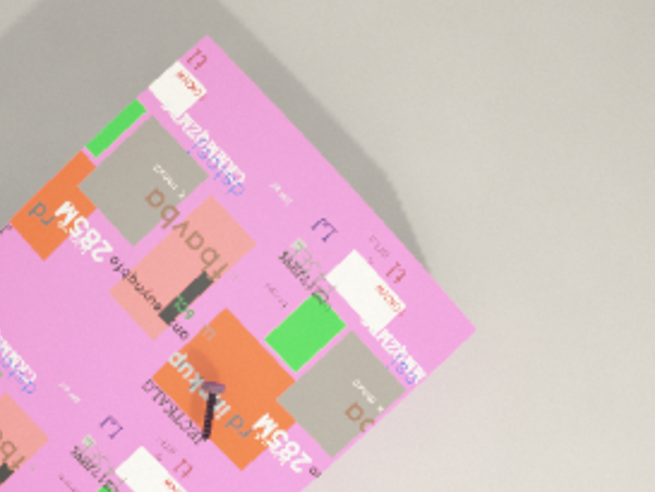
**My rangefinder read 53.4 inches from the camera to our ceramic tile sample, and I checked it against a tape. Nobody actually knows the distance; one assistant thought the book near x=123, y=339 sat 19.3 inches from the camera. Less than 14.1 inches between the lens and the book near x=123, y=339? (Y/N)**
Y

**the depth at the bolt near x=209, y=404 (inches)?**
Estimated at 8.7 inches.

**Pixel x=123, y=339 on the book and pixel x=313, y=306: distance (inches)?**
It's about 2.4 inches.

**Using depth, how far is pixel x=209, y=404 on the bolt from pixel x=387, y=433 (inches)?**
Straight line: 3 inches.

